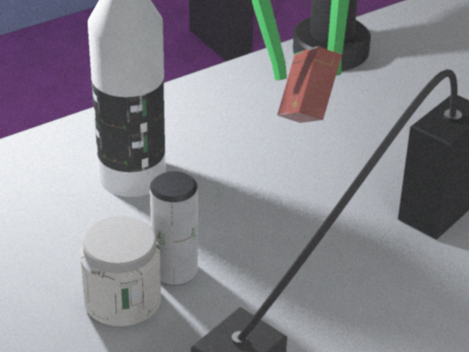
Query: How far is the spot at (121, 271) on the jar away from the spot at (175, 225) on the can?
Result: Around 9 cm.
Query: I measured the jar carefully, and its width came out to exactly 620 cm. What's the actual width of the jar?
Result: 620 cm can't be right. It looks like about 8 cm.
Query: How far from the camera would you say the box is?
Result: Around 120 cm.
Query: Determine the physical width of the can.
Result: Around 5 cm.
